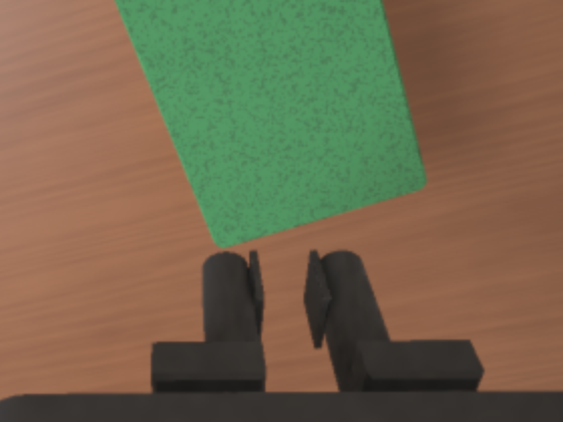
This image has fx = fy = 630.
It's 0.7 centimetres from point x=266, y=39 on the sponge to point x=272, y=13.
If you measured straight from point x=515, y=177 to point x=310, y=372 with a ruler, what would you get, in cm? 10.7 cm
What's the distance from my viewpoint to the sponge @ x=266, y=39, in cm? 17 cm
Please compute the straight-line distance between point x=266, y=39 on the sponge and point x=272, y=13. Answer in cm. 0.7 cm
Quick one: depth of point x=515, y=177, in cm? 23.1 cm
